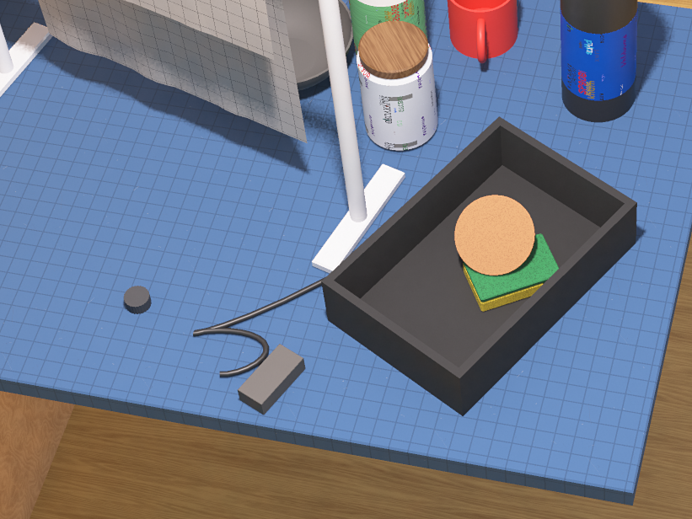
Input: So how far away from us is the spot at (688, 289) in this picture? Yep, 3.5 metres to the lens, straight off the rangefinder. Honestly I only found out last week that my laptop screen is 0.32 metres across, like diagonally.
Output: 3.5 metres.
